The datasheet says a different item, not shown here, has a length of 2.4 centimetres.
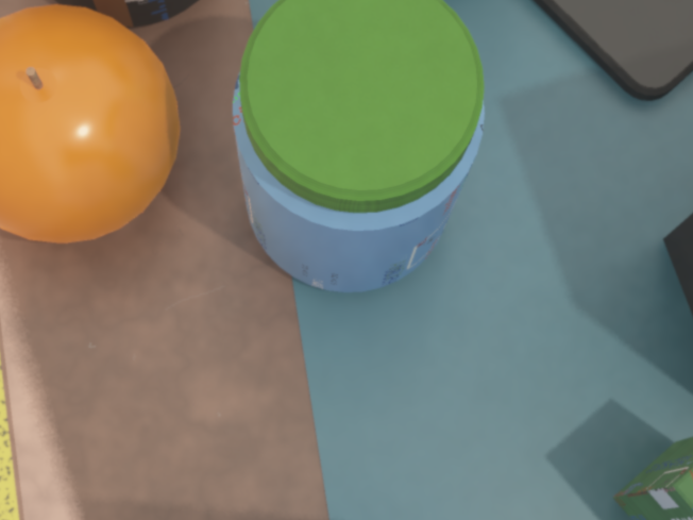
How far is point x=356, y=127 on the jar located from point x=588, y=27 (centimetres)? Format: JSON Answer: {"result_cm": 13.9}
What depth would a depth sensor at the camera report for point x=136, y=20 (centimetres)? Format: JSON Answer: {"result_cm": 39.9}
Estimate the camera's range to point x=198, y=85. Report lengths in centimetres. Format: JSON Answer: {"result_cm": 40.6}
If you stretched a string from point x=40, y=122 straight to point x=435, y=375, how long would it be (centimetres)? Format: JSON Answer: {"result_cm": 14.1}
